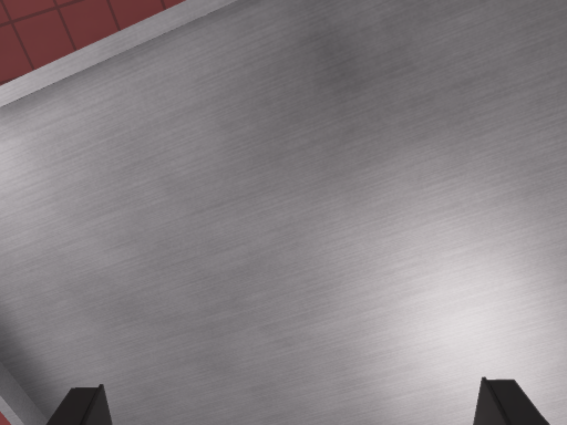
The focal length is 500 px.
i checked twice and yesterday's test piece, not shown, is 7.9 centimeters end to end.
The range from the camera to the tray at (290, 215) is 15.9 centimeters.
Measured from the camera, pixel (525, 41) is 13.4 centimeters away.
